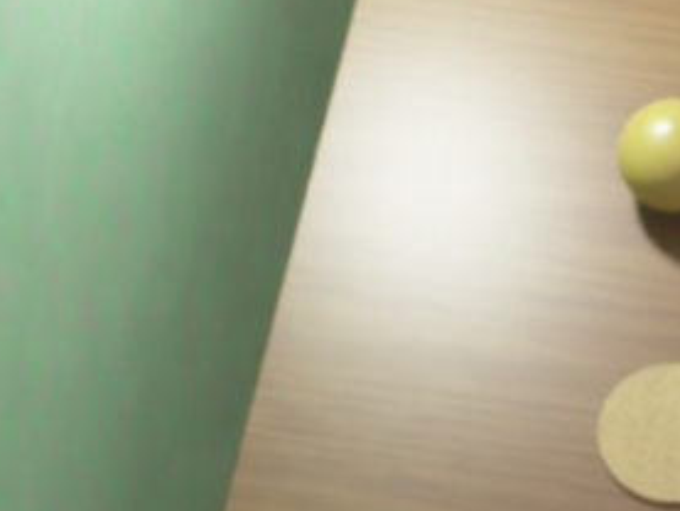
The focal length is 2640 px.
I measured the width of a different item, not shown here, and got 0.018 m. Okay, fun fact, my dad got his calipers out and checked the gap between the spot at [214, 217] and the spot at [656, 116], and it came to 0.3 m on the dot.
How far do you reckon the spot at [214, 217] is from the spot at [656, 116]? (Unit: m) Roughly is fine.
0.3 m.
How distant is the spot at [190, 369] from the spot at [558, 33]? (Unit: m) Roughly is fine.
About 0.3 m.
